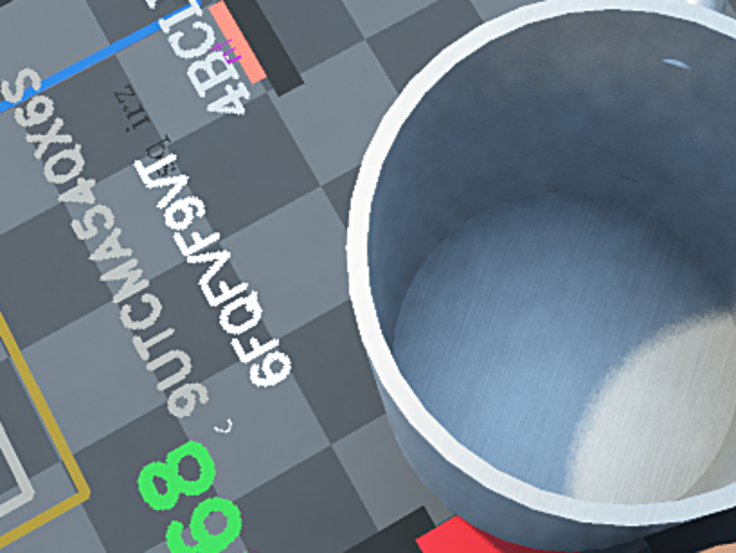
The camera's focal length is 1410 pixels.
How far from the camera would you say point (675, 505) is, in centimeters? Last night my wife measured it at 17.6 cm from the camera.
17.6 cm
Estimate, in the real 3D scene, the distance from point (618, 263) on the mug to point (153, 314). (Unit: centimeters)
9.2 cm
